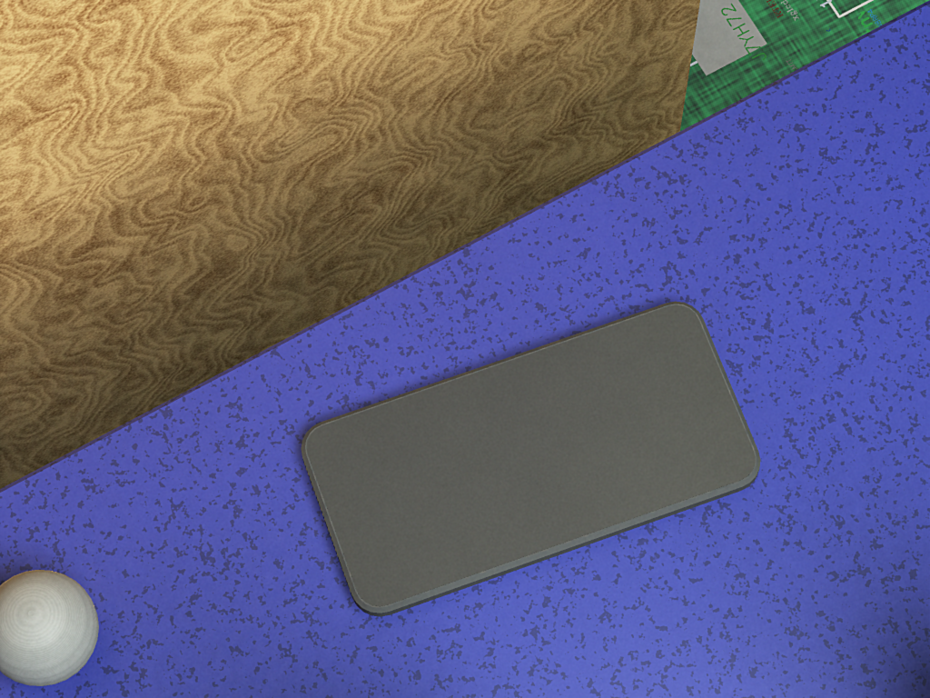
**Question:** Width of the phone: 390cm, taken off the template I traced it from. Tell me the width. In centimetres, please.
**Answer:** I think there's been a mix-up: it looks like 7.4cm, not 390cm.

